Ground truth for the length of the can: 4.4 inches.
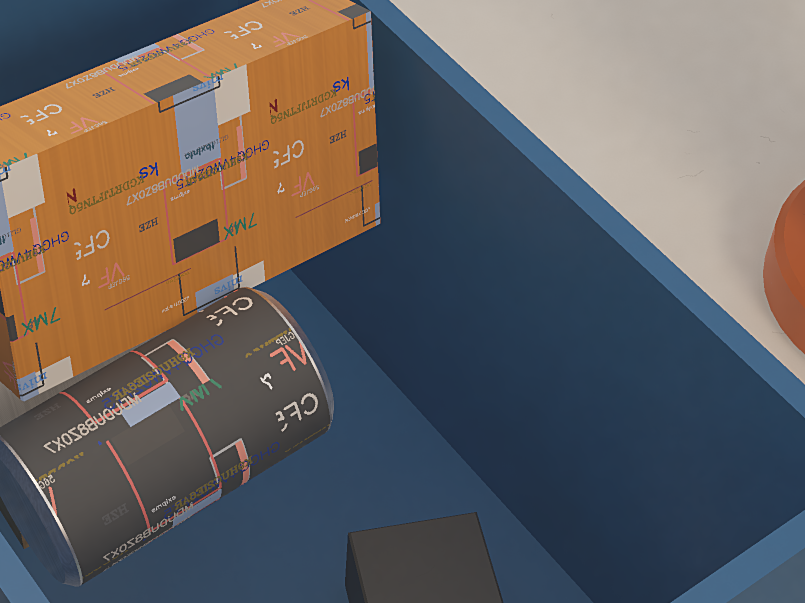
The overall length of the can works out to 4.4 inches.
